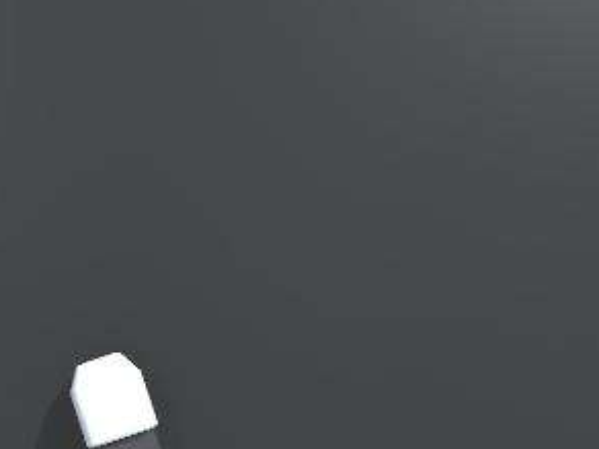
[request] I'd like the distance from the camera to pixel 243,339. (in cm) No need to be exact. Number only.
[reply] 27
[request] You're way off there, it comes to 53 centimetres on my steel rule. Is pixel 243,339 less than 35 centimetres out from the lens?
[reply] no
